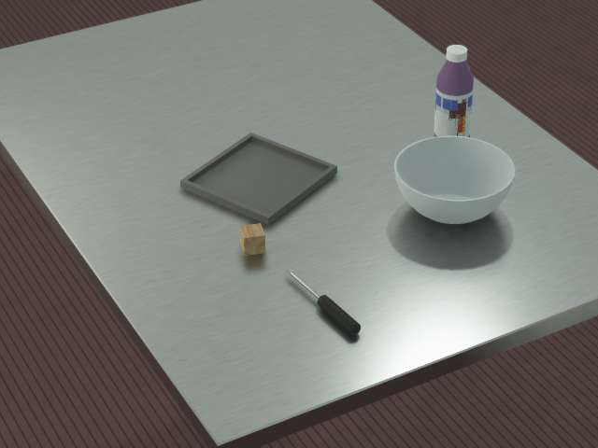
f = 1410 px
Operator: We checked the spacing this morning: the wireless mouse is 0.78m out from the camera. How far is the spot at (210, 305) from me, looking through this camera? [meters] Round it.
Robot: The depth of the spot at (210, 305) is 1.8m.
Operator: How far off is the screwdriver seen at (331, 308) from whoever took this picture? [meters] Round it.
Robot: In camera coordinates, the screwdriver seen at (331, 308) has a depth of 1.8m.
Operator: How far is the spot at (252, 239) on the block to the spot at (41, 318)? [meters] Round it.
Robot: As the crow flies, the spot at (252, 239) on the block to the spot at (41, 318) is 1.3m.
